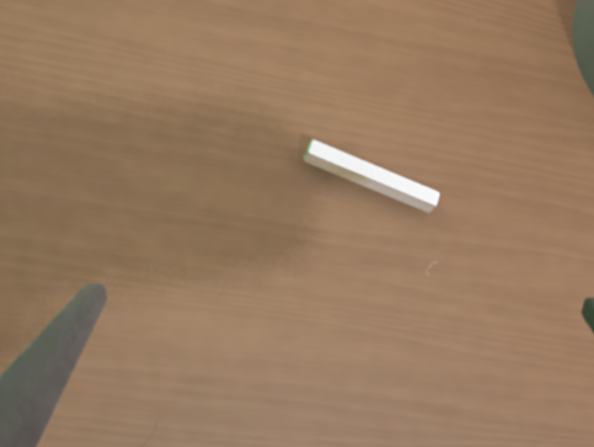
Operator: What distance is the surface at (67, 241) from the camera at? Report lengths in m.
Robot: About 0.175 m
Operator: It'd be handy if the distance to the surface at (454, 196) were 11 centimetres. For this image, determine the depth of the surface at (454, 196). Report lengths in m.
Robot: About 0.208 m
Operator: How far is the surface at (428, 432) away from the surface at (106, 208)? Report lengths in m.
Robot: About 0.121 m
